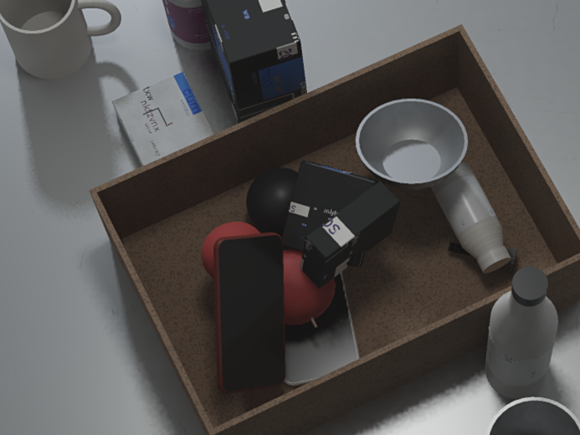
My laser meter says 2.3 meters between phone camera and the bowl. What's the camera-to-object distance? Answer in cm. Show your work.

Depth ~ 230.0 cm (from the question)
No estimate is needed, so the answer is 230.0 cm.
